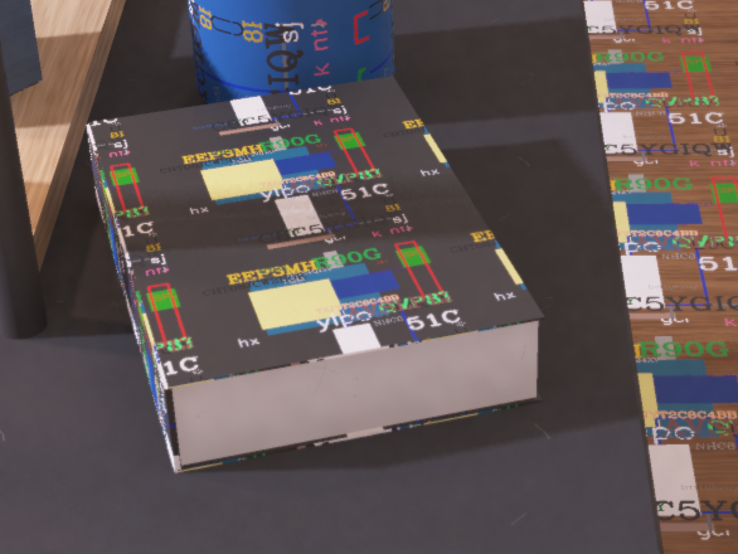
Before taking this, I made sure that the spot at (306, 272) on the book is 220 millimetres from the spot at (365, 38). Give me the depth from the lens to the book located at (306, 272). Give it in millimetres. 757 millimetres
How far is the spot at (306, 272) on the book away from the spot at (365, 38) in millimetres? 220 millimetres
